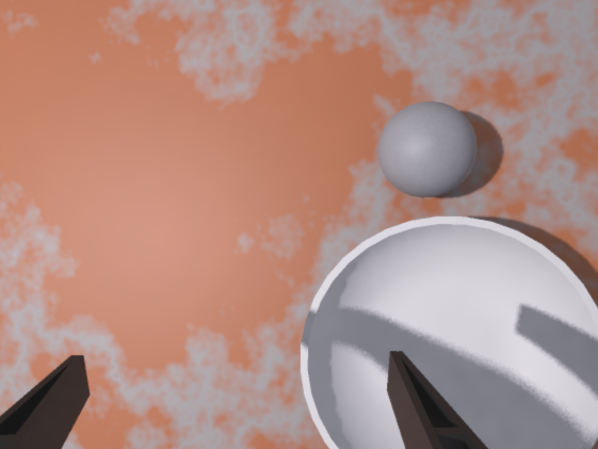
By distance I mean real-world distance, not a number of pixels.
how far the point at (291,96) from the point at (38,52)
It comes to 5.4 inches.
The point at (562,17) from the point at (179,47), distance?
It's about 7 inches.
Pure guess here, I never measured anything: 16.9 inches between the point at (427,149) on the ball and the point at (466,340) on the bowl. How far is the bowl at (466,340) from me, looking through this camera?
The bowl at (466,340) sits about 8.2 inches away.
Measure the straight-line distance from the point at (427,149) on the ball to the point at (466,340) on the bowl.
It comes to 3.5 inches.
